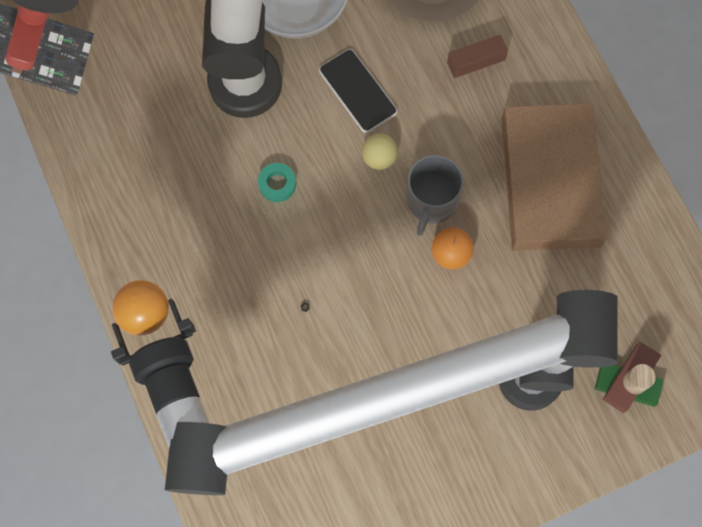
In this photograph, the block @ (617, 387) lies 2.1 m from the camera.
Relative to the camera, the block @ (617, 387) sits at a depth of 2.1 m.
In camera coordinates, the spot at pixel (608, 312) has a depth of 1.7 m.
